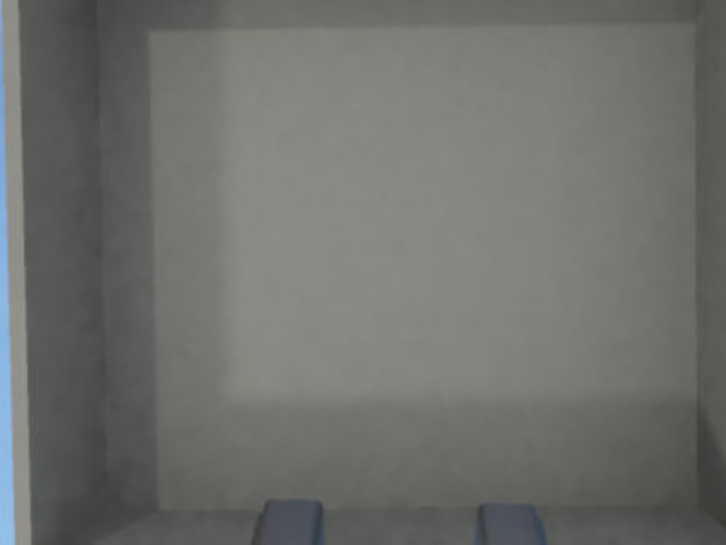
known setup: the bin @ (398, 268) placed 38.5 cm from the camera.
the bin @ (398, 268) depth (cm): 38.5
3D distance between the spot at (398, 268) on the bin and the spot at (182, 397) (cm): 14.2
